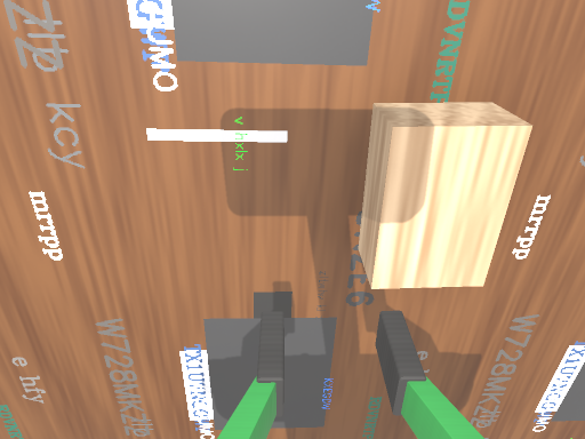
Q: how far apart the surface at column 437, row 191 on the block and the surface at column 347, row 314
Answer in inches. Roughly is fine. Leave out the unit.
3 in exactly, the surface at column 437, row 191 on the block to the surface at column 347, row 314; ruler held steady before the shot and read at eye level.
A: 3
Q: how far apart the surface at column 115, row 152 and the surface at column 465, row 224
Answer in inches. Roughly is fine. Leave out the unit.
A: 4
